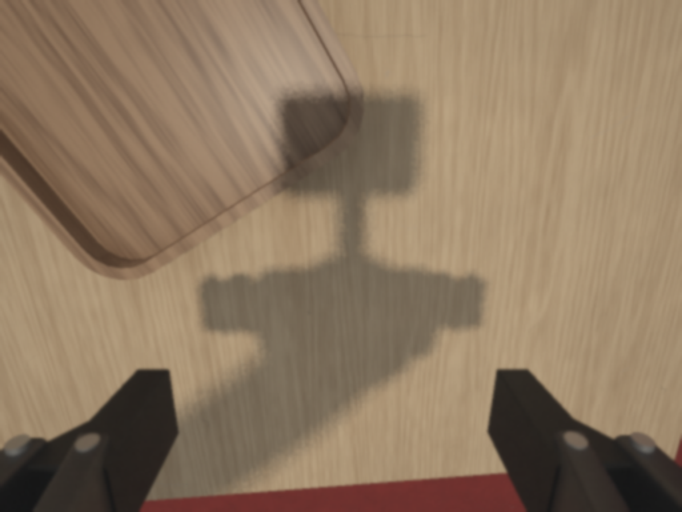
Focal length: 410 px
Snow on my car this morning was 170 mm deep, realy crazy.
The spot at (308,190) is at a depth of 219 mm.
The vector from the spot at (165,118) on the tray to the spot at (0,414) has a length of 214 mm.
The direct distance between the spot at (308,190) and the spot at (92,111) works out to 111 mm.
